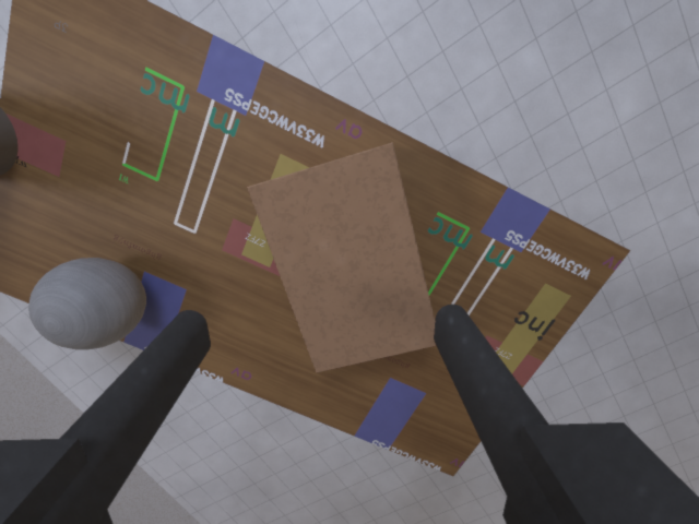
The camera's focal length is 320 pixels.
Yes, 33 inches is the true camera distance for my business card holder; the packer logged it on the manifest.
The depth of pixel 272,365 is 11.3 inches.
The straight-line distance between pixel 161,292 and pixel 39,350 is 5.4 inches.
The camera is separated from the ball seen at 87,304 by 8.2 inches.
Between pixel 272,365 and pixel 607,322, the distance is 11.2 inches.
